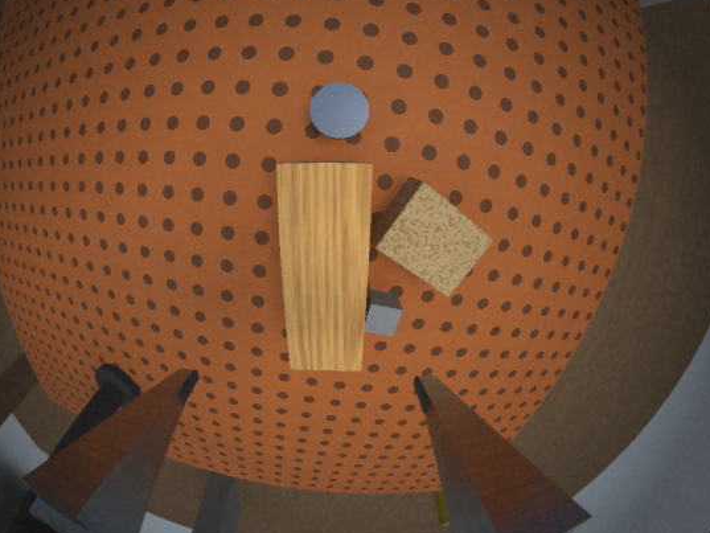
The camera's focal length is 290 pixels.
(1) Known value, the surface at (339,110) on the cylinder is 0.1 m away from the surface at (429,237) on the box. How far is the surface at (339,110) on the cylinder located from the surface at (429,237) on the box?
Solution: It comes to 0.1 m.
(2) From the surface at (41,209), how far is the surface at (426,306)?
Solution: Straight line: 0.432 m.
